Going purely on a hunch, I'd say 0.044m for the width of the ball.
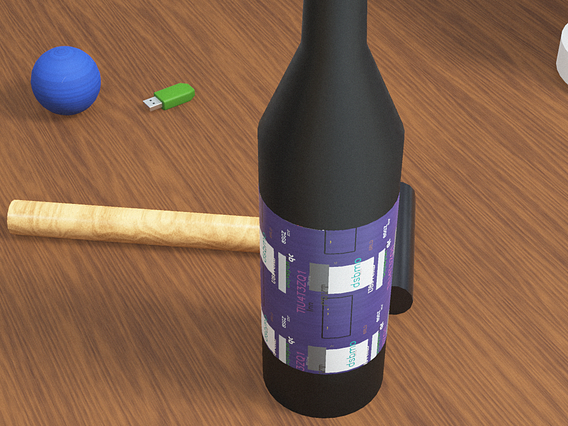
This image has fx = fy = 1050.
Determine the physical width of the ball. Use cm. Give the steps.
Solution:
Distance ≈ 85.2 cm
Endpoints: (31, 80), (100, 80)
Span in pixels = 100 − 31 = 69 px
Actual span = distance × span in pixels ÷ focal length = 85.2 × 69 ÷ 1050 = 5.6 cm
